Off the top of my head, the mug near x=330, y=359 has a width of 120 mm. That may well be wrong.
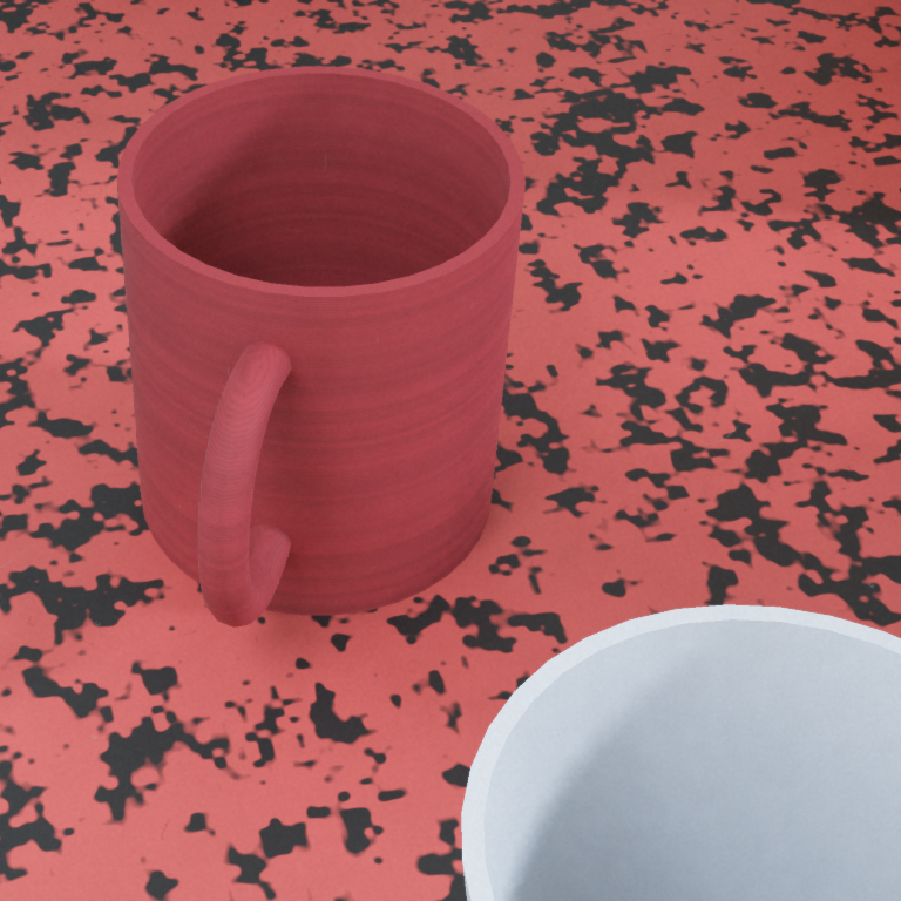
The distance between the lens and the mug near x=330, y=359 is 348 mm.
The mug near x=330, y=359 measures 80 mm across.
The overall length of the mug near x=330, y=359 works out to 121 mm.
